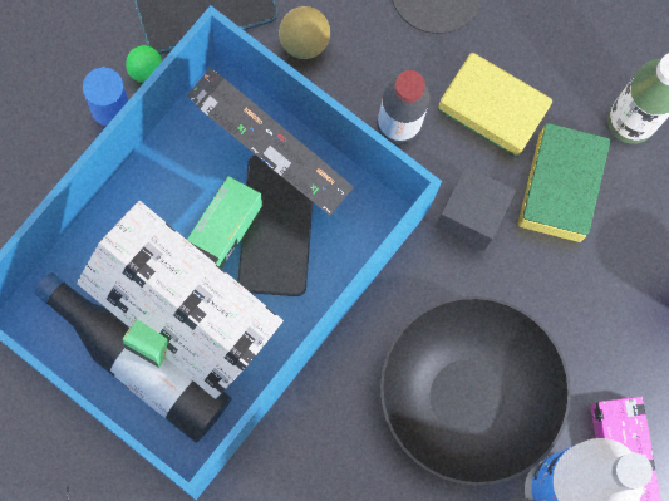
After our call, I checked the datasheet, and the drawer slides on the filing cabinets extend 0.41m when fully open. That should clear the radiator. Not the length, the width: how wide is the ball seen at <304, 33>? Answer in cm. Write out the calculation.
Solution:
Depth ≈ 152.5 cm
Endpoints: (286, 50), (321, 15)
Apparent size = √((321 − 286)² + (50 − 15)²) = 49 px
Focal length ≈ 1410 px
True size = depth × apparent size ÷ focal length = 152.5 × 49 ÷ 1410 = 5.3 cm
